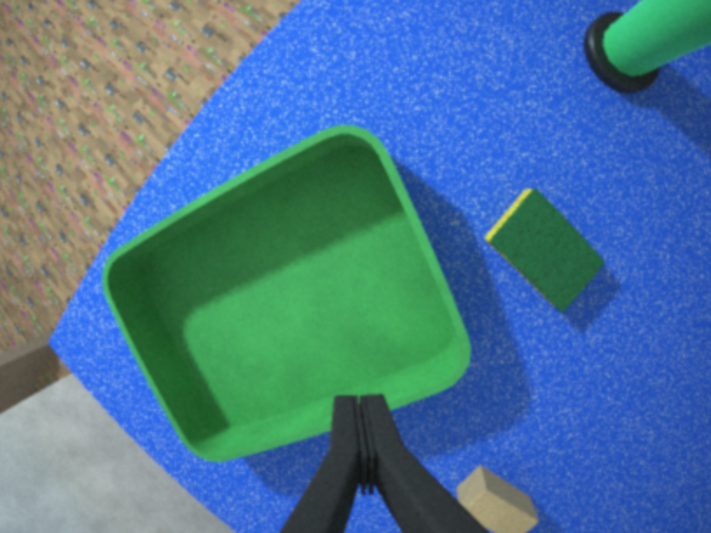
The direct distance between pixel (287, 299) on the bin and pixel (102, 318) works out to 25.6 cm.
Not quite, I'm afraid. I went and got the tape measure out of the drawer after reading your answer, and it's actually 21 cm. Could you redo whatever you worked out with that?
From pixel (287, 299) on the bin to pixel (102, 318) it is 21 cm.
